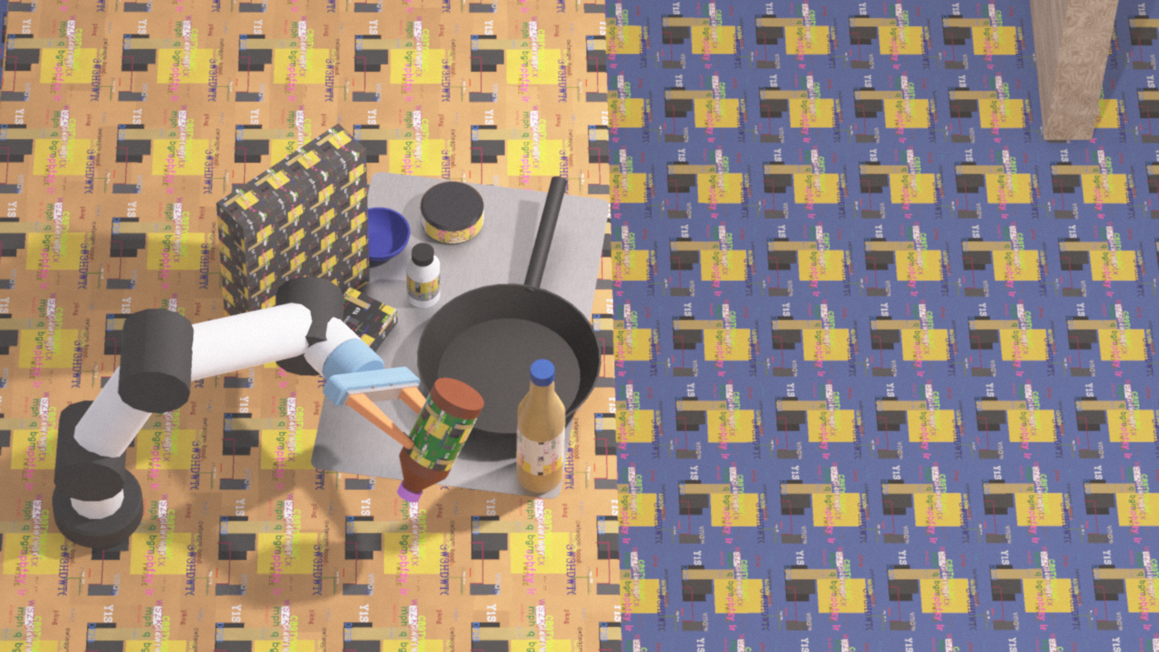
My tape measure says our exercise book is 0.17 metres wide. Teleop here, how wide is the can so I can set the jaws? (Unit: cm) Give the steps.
Distance from the camera ~ 567.0 cm
Endpoints: (420, 212), (483, 212)
Size in pixels = 483 - 420 = 63 px
Focal length ~ 4250 px
Physical size = distance from the camera * size in pixels / focal length = 567.0 * 63 / 4250 = 8.4 cm
